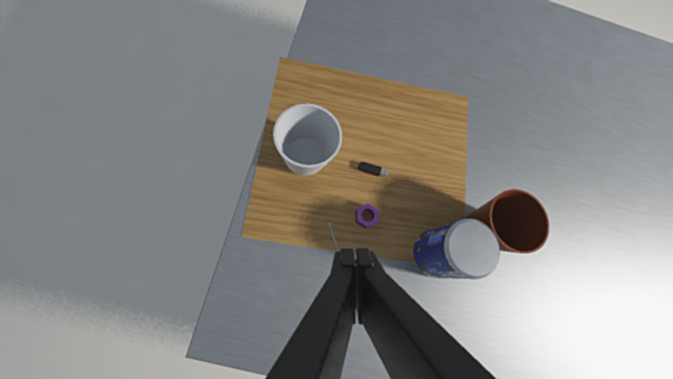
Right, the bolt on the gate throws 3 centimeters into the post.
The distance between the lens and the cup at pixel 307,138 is 51 centimeters.
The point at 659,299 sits 54 centimeters from the camera.
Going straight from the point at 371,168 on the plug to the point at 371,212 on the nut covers 7 centimeters.
